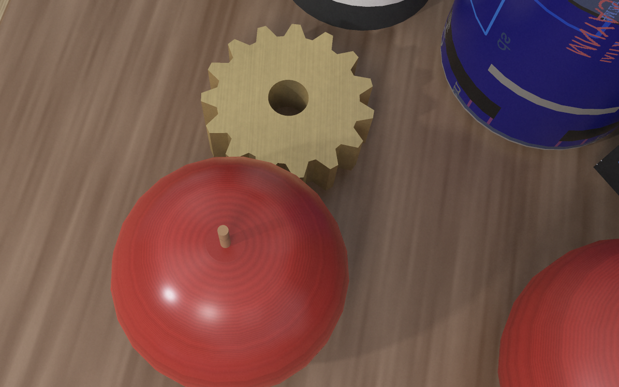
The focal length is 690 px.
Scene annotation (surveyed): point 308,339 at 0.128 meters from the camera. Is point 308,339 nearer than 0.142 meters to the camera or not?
yes
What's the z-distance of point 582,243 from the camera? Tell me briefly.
The camera sees point 582,243 at a depth of 0.172 meters.
